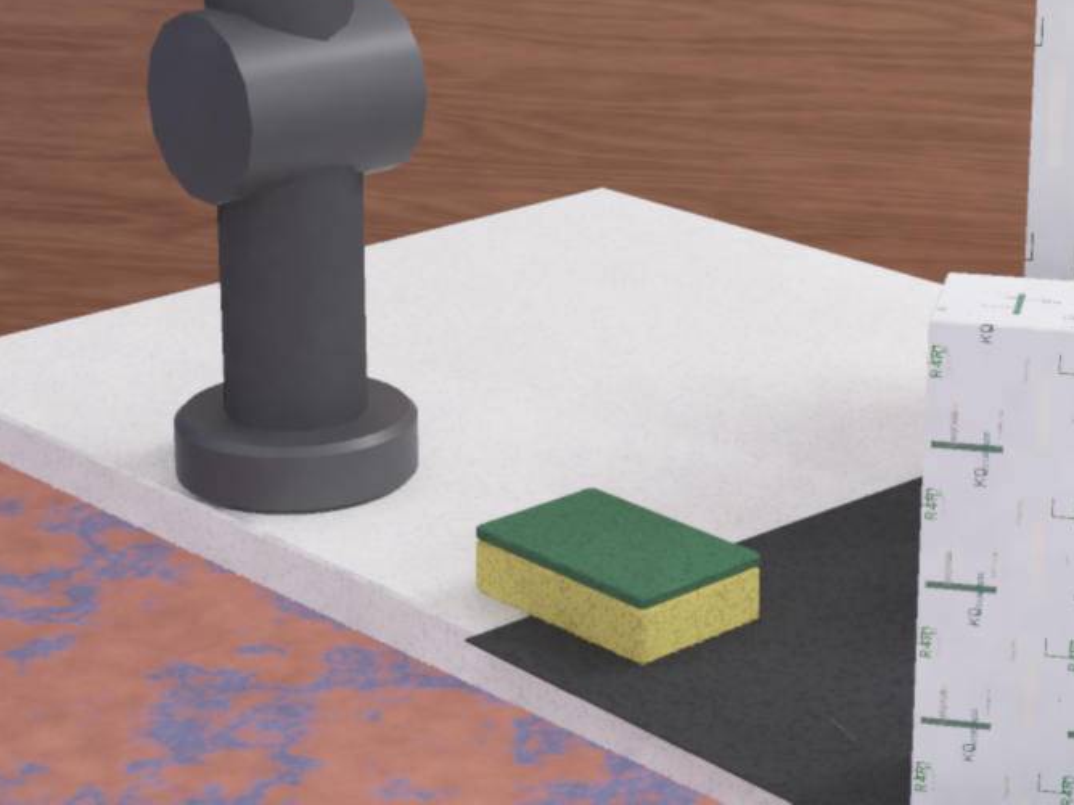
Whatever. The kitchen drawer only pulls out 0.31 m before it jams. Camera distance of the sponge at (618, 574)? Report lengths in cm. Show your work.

Actual span ≈ 12.6 cm
Edge pixels: (484, 522), (740, 625)
Apparent span = √((740 - 484)² + (625 - 522)²) = 276 px
Focal length ≈ 2850 px
Distance from the camera = focal length × actual span / apparent span = 2850 × 12.6 / 276 = 130.1 cm
